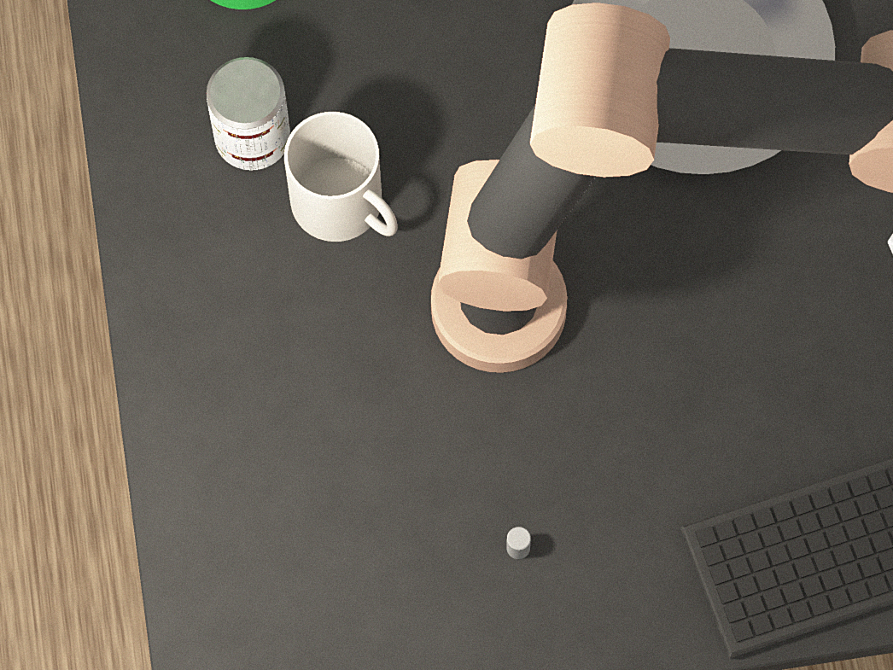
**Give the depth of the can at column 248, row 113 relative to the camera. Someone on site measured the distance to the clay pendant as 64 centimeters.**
approx. 299 centimeters

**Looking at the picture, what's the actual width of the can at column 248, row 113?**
approx. 7 centimeters

